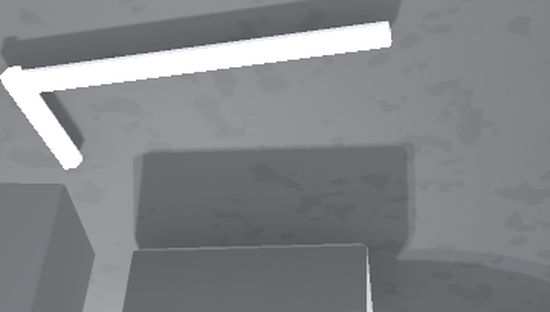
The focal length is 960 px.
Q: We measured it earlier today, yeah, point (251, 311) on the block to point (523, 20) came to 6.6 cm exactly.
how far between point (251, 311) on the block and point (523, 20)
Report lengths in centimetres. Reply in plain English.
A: 6.6 cm, as you mentioned.
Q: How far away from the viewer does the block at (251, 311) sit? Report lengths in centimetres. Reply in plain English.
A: 15.5 cm.
